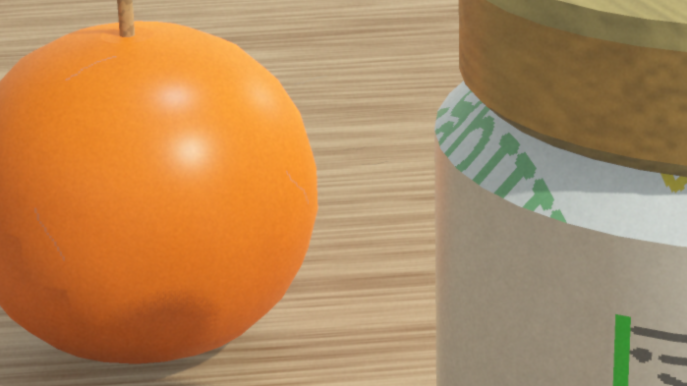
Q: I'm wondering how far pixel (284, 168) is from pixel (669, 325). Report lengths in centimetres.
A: I get 13.2 cm.
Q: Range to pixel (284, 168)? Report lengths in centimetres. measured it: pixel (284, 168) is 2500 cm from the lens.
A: It looks closer to 30.2 cm, so I'd double-check that 2500 cm.
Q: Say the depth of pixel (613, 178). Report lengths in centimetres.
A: Roughly 18 cm.
